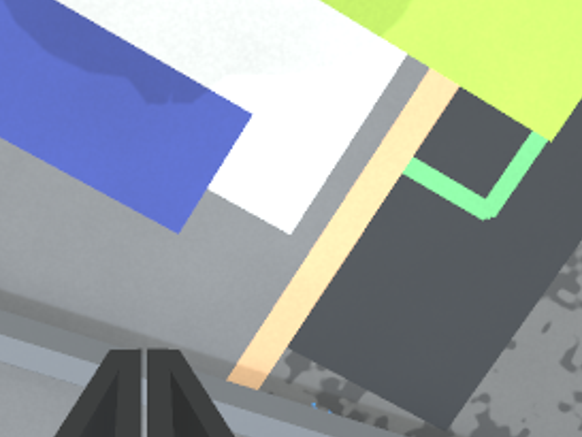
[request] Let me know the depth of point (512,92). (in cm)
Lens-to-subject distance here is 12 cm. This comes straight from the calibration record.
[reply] 12 cm
